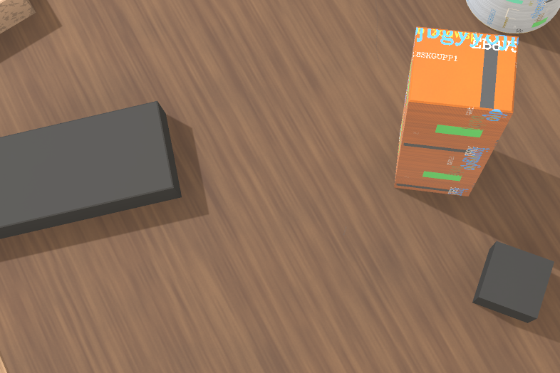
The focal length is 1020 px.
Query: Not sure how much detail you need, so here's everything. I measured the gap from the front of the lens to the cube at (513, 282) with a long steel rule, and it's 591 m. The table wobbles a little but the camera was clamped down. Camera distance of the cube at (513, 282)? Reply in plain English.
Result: About 591 mm, going by the photo. Is 591 m a typo?
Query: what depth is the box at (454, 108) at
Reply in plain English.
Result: It's roughly 463 mm from the lens.
